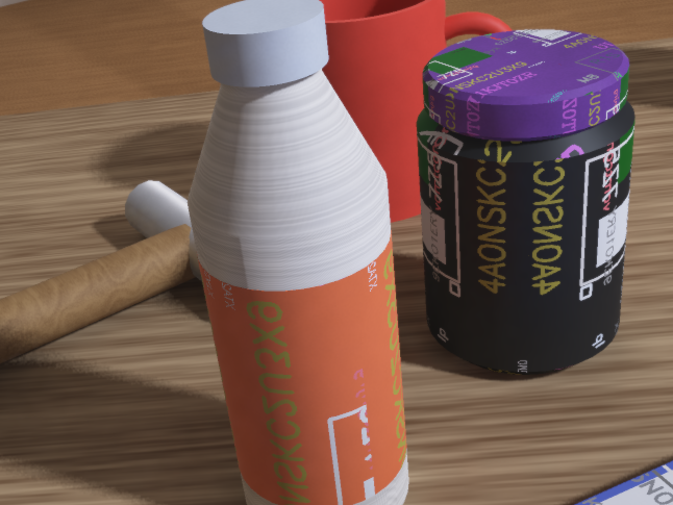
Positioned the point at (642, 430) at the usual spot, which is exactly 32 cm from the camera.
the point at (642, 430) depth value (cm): 32
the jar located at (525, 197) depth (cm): 30.6
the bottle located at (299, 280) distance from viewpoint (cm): 23.8
